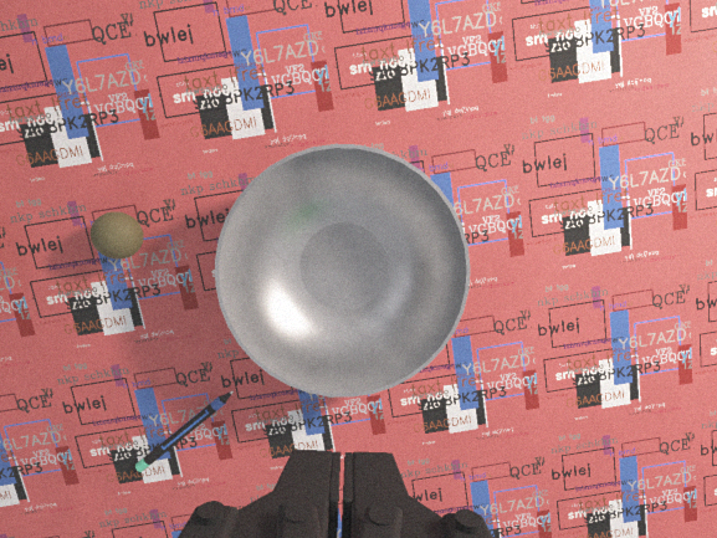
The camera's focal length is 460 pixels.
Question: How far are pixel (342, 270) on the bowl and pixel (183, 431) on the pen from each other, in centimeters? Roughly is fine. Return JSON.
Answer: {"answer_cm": 21}

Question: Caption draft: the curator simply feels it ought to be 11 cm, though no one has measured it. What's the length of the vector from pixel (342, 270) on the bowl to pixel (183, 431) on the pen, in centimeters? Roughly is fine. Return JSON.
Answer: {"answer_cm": 21}

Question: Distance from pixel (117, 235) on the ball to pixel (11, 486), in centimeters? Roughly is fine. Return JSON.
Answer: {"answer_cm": 28}

